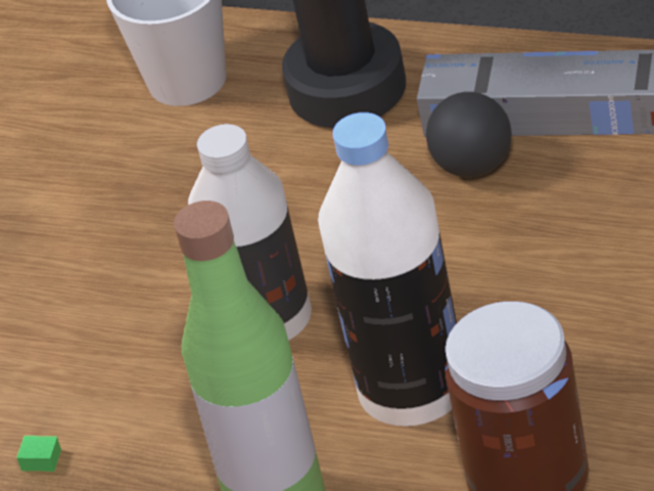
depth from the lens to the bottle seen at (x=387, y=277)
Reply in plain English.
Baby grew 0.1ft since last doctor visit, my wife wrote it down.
Depth: 5.2ft.
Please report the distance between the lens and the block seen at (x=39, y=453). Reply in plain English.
About 5.5ft.
